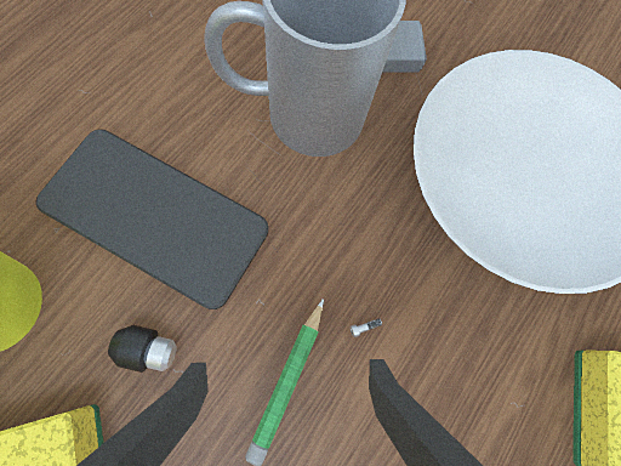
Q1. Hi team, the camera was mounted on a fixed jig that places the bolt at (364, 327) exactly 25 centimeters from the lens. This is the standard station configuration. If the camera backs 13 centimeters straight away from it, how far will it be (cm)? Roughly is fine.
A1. 38 centimeters

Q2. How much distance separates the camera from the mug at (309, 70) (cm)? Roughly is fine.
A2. 20 centimeters

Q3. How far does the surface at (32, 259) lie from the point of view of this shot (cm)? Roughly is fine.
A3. 26 centimeters

